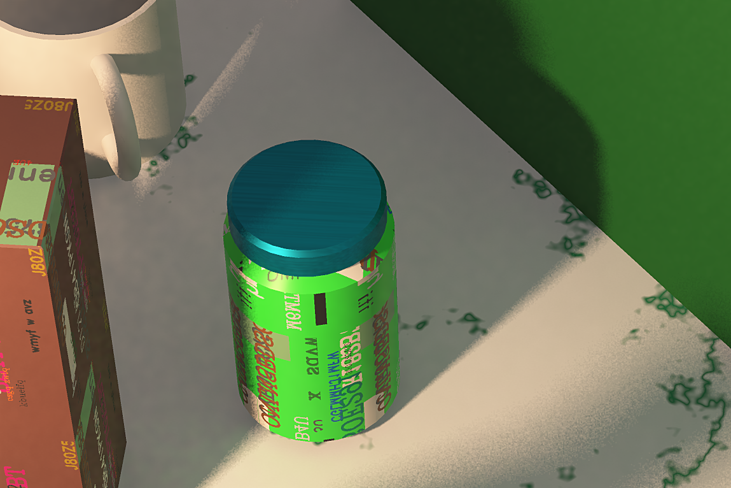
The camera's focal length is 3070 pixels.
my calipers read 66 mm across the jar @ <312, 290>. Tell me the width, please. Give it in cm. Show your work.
True span = 6.6 cm, as given
No estimate is needed, so the answer is 6.6 cm.
